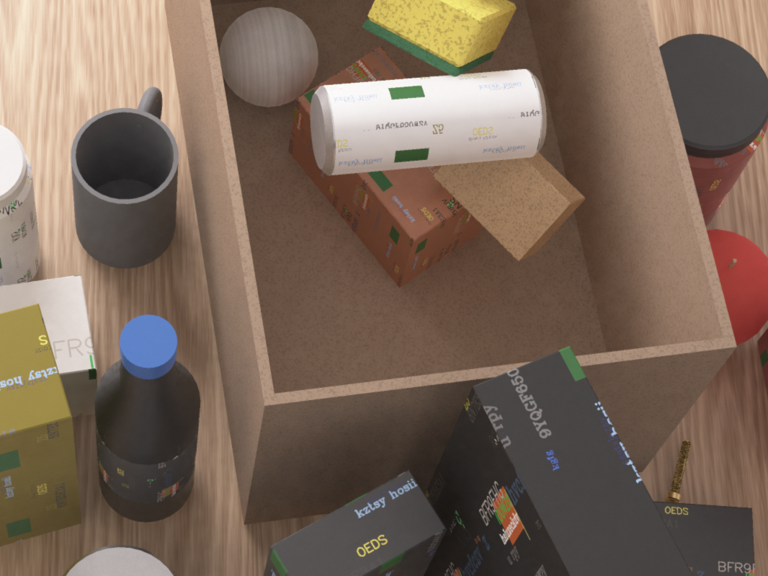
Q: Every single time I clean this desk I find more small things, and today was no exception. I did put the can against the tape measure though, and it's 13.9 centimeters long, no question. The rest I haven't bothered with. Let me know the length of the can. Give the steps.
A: True size ~ 13.9 cm (as stated)
Answer: 13.9 cm
